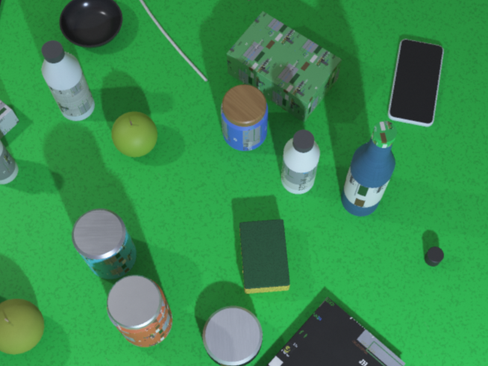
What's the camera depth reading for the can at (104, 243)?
100.6 cm.
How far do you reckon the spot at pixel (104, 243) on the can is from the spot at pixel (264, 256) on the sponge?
23.3 cm.
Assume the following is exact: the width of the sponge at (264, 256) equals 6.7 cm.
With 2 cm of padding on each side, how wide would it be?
10.7 cm.
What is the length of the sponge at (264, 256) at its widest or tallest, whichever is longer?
10.8 cm.
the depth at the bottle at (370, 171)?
100.1 cm.
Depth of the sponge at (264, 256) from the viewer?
108.5 cm.
